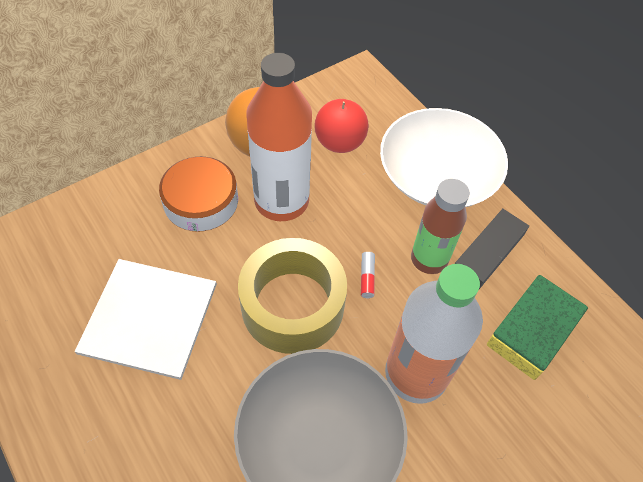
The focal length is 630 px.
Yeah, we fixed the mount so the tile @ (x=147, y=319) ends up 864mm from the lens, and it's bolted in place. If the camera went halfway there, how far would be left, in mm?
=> That would be 432mm.
